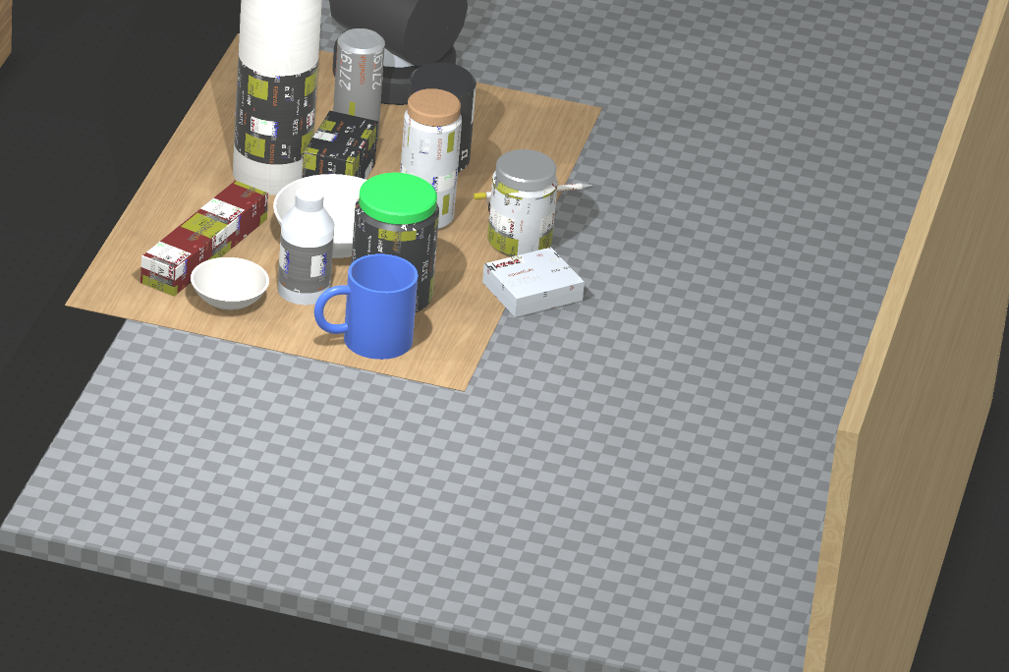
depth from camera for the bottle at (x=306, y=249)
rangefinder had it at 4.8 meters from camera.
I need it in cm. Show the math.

Depth ≈ 480.0 cm (your figure)
Answer: 480.0 cm
